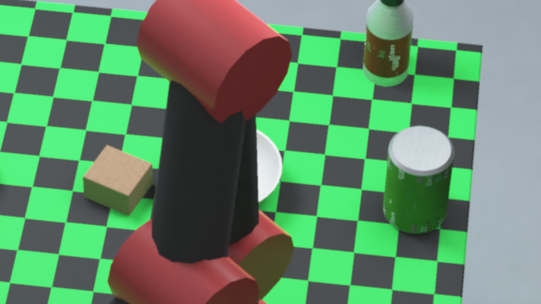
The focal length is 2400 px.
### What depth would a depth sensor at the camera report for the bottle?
283 centimeters

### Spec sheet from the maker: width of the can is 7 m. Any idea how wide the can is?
It looks closer to 7 centimeters, so I'd double-check that 7 m.

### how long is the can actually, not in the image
13 centimeters

